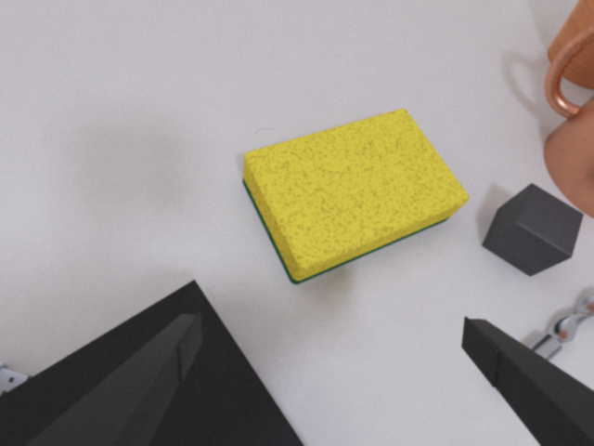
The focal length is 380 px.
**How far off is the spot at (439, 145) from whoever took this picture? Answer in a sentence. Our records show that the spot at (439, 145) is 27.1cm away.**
The depth is 27.1cm.

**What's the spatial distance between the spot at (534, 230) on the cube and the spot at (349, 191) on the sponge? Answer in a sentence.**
It comes to 10.3cm.

